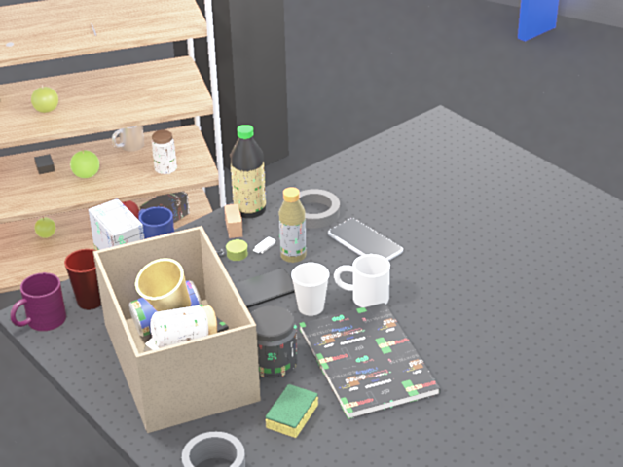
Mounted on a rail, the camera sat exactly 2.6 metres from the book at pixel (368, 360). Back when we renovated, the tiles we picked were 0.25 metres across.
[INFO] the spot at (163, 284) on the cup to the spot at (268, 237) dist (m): 0.51
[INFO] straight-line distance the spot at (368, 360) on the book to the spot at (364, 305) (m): 0.2
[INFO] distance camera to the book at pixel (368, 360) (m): 2.6
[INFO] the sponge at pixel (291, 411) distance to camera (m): 2.45
